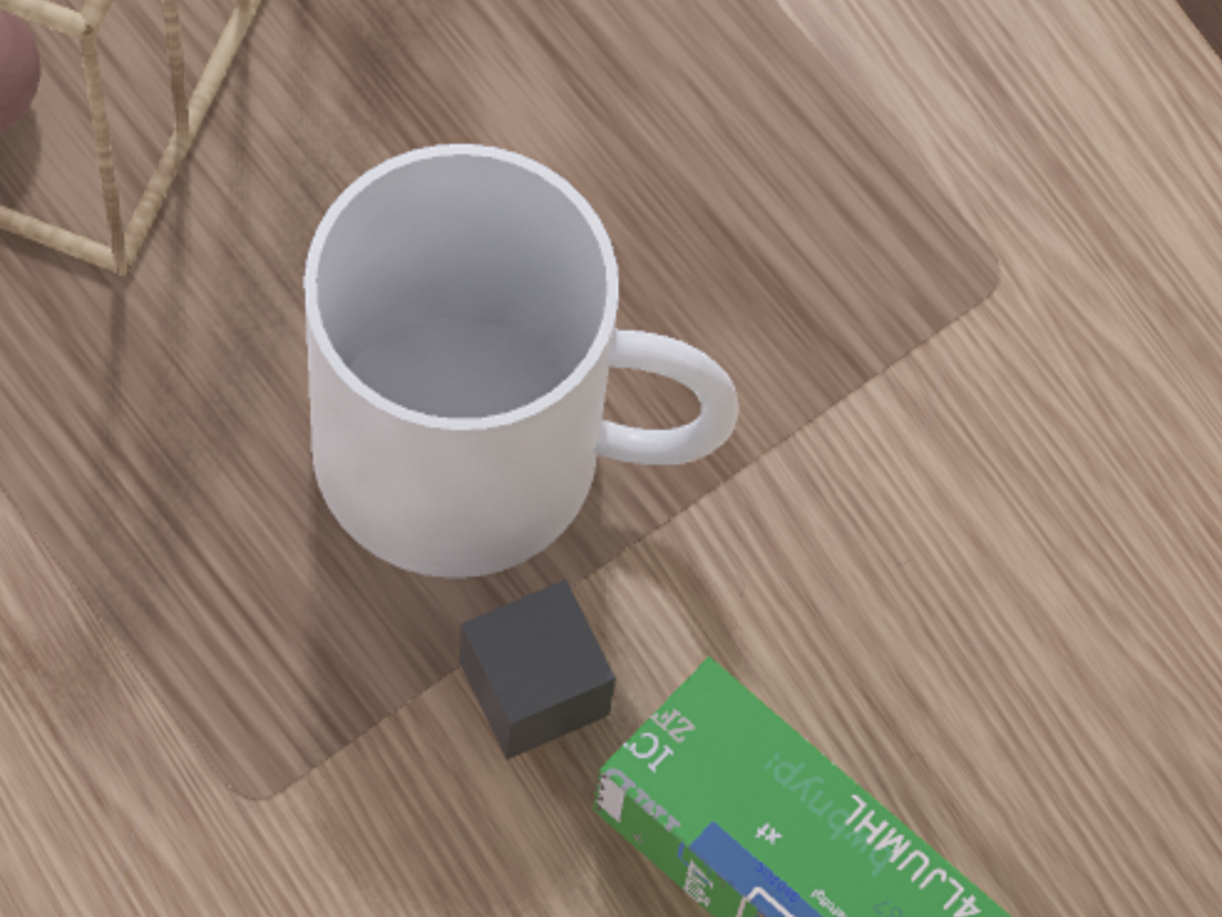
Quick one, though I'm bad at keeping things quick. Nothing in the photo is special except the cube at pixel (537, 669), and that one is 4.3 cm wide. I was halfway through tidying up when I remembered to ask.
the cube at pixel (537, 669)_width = 4.3 cm
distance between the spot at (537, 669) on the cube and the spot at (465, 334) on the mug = 14.3 cm
